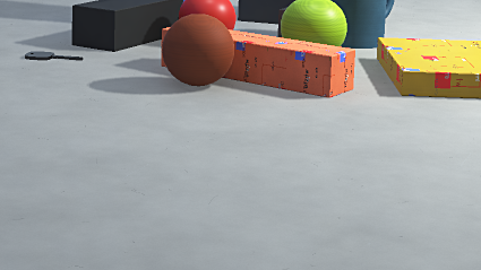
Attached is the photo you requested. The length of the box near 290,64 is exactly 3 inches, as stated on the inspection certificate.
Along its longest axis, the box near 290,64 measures 3 inches.
